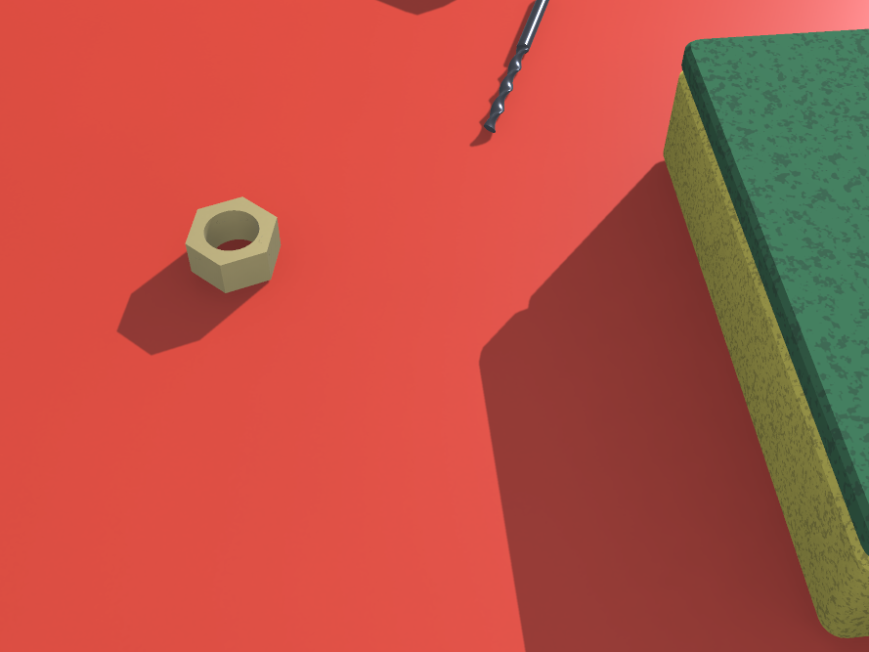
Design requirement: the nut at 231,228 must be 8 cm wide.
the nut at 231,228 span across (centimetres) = 2
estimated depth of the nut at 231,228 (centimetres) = 24
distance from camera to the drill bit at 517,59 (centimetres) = 28
